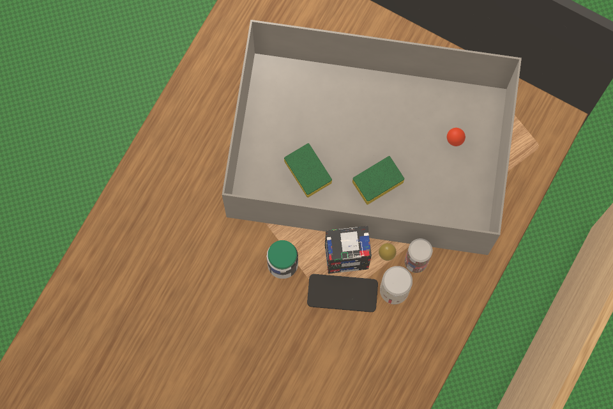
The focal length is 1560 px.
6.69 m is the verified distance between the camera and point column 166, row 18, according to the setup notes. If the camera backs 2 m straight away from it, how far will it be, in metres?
8.69
